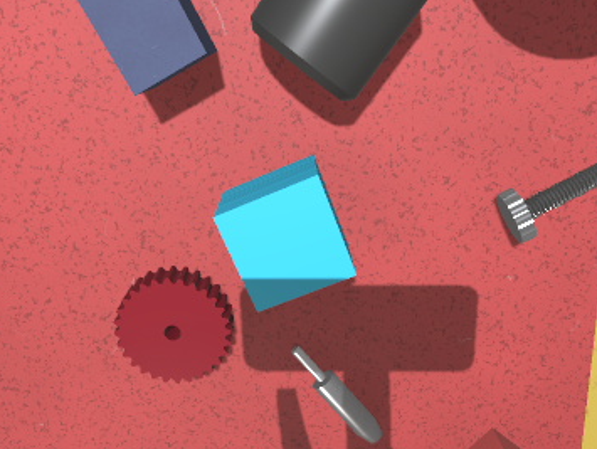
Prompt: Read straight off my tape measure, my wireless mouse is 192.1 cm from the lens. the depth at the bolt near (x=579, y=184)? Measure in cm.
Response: 21.1

